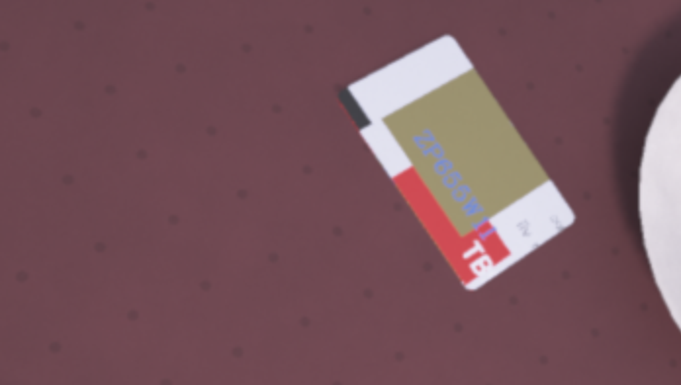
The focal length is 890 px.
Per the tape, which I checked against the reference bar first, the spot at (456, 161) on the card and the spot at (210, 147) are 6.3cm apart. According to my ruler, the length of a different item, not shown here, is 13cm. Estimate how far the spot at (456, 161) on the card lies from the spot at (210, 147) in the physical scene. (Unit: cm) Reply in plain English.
It's 6.3cm.
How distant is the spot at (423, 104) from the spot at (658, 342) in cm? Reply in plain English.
Straight line: 9.1cm.
